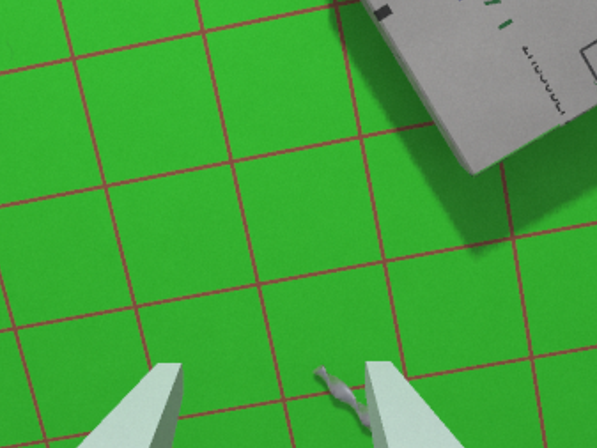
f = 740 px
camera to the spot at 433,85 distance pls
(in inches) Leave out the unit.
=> 8.4
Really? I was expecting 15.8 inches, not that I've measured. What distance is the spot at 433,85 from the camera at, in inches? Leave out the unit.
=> 8.4
